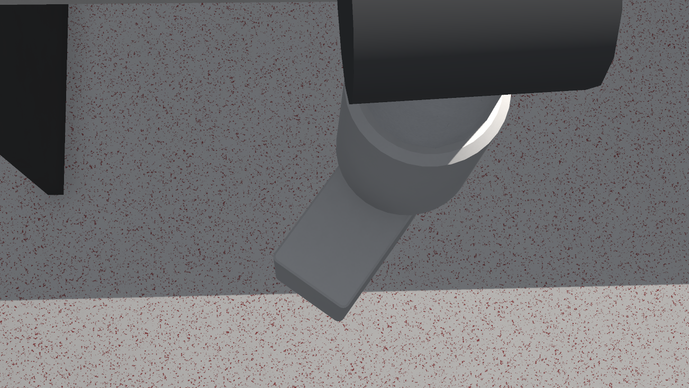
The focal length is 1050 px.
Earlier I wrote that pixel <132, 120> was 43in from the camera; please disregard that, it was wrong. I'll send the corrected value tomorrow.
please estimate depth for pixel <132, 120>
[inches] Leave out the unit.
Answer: 54.9
